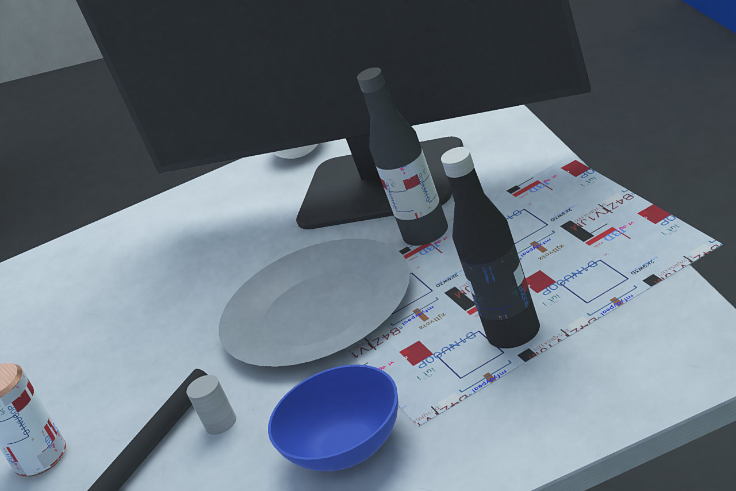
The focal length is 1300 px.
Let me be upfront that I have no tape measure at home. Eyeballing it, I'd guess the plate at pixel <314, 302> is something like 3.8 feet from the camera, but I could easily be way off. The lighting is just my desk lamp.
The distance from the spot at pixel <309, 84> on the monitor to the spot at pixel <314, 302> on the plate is 1 foot.
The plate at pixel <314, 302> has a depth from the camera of 5.2 feet.
